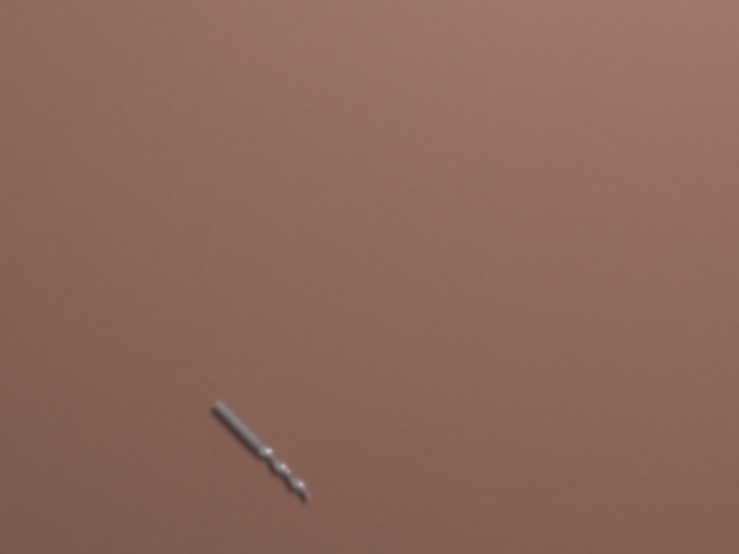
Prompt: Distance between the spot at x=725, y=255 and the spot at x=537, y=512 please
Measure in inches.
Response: 5.3

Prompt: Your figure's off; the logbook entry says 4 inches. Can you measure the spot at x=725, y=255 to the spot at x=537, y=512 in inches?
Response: 4

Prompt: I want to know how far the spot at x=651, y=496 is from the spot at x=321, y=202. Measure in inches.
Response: 5.7

